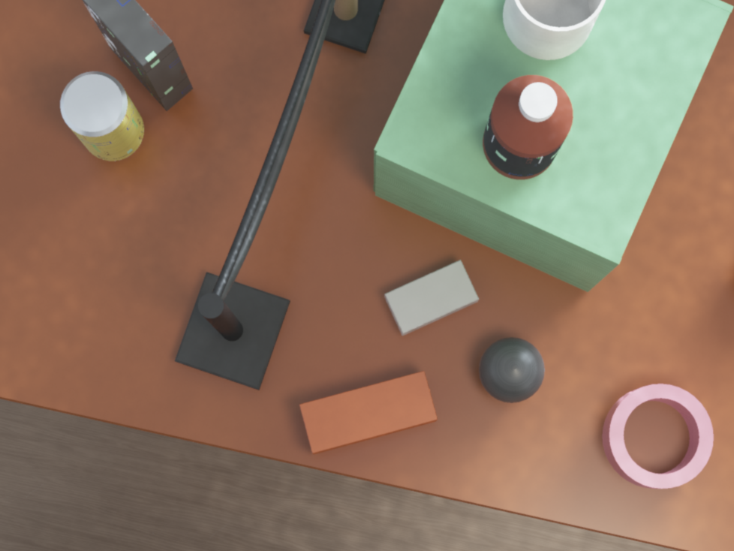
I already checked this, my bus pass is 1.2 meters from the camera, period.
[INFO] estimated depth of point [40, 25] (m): 1.66
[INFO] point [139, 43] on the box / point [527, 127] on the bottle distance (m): 0.4
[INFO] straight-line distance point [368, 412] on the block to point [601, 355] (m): 0.25
